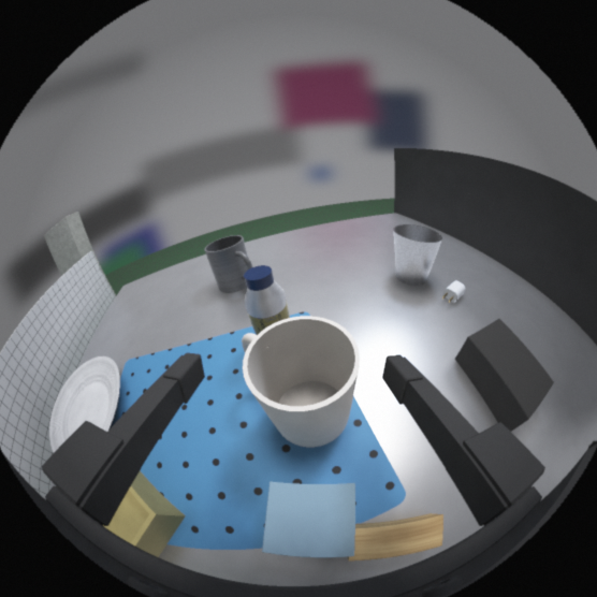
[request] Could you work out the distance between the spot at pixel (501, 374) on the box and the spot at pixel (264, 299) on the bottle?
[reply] 267 mm
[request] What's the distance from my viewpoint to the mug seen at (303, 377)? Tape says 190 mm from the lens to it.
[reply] 190 mm
